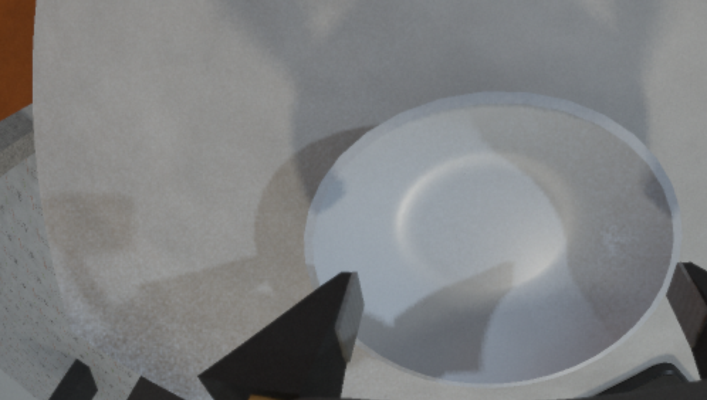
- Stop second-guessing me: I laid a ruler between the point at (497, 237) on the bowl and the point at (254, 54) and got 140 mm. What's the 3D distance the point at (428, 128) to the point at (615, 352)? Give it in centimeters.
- Approximately 20.2 centimetres.
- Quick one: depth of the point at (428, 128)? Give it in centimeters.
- Approximately 15.6 centimetres.
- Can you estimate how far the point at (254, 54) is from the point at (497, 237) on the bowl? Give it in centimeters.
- 14 centimetres.
